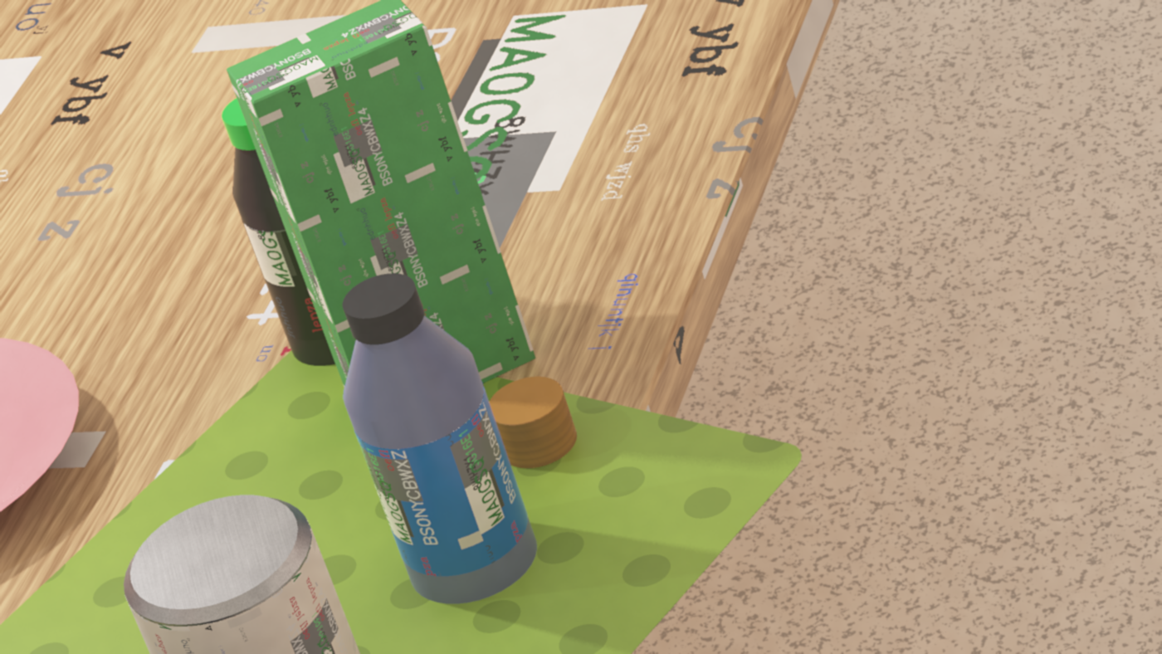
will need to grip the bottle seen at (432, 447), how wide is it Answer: My estimate is 0.05 meters.
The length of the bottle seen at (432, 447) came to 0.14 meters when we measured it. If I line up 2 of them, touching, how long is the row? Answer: It works out to 0.28 meters.
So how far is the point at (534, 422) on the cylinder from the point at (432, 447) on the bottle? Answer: 0.1 meters
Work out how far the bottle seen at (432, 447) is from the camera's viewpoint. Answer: The camera is 1.31 meters from the bottle seen at (432, 447).
